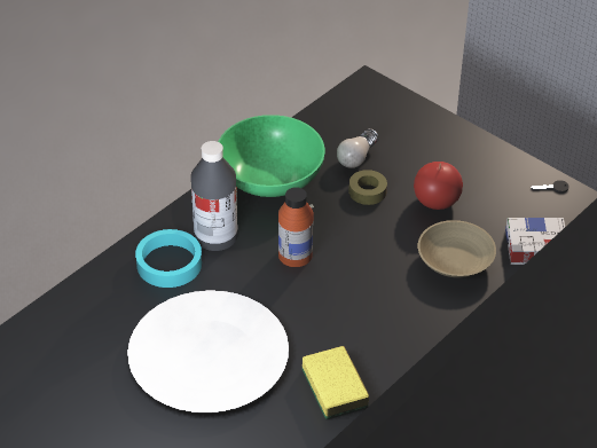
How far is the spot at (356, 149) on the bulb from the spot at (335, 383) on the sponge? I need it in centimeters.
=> 45
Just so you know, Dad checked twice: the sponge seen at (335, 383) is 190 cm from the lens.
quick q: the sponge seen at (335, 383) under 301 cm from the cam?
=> yep
